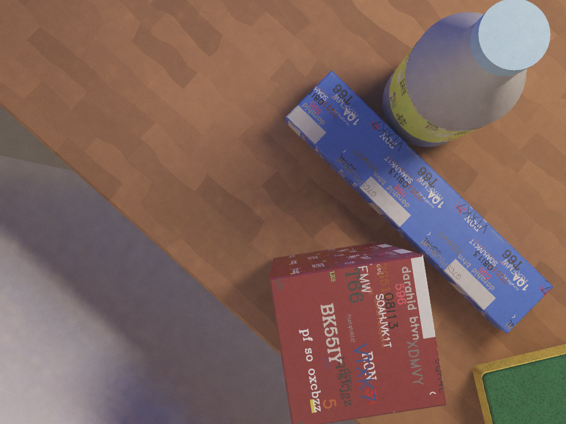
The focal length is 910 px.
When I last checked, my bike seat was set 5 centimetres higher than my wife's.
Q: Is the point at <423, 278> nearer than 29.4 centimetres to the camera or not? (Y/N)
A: N
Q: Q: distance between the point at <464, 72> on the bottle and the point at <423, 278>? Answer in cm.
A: 9.8 centimetres
